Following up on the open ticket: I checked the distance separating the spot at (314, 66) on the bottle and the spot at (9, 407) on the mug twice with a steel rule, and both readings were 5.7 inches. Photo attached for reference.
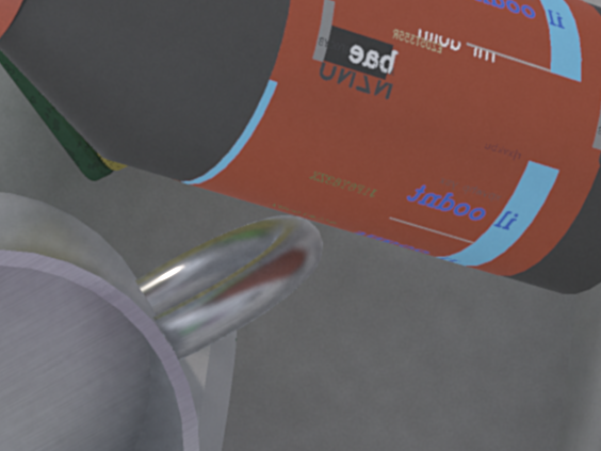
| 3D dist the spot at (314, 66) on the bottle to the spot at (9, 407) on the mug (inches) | 5.7 |
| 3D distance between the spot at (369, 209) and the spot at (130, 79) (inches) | 2.2 |
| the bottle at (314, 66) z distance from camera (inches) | 28.4 |
